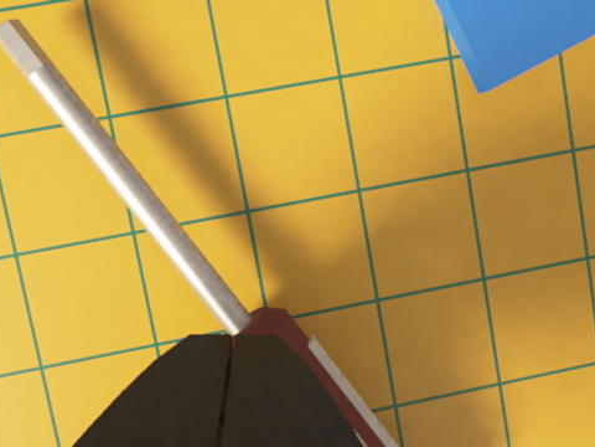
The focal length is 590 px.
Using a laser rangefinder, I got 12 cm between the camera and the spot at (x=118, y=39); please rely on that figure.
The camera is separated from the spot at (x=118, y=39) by 12 cm.
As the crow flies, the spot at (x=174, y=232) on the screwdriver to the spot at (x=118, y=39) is 4 cm.
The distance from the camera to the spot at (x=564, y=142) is 13 cm.
